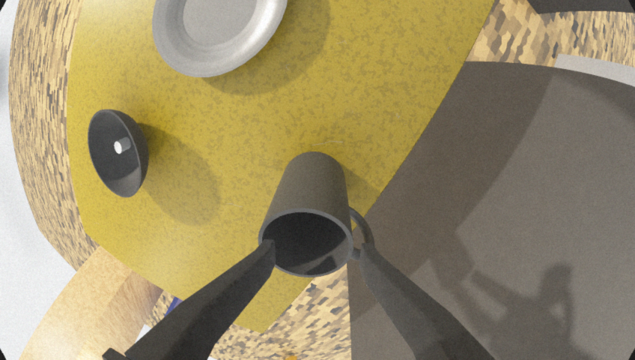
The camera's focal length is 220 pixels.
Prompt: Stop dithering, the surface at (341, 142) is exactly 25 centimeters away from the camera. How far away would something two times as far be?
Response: It works out to 50 centimeters.

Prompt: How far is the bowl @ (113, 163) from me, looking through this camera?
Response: It's 25.4 centimeters away.

